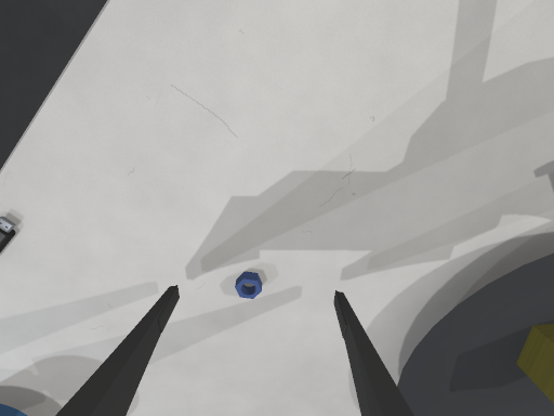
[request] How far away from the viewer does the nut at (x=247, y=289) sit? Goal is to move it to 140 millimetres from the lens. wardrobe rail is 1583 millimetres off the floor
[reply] 179 millimetres
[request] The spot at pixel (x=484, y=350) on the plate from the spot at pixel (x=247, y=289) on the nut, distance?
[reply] 205 millimetres
